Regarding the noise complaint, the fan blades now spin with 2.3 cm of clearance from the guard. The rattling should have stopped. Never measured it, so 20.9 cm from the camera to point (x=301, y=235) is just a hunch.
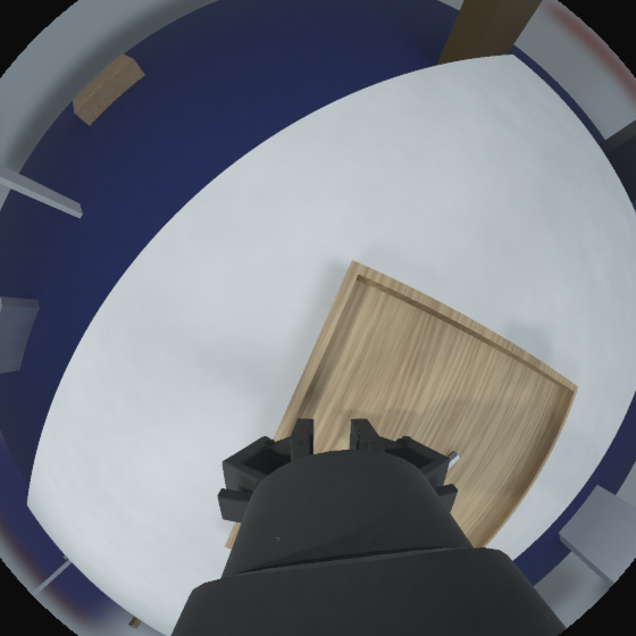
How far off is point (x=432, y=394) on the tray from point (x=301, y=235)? Approximately 15.9 cm.
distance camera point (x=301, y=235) Approximately 18.1 cm.
